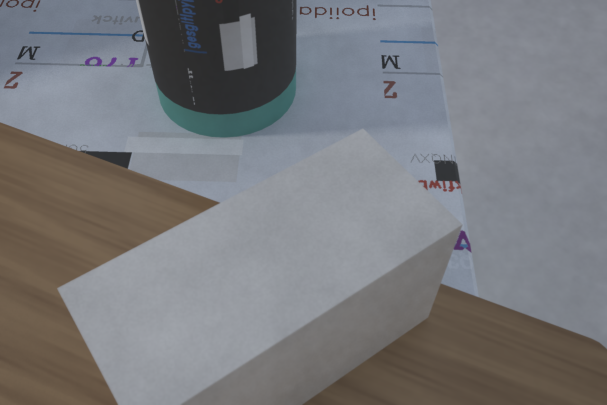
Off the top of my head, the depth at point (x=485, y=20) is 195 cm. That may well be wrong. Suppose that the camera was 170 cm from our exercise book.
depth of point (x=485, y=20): 162.5 cm
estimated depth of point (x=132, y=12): 34.4 cm
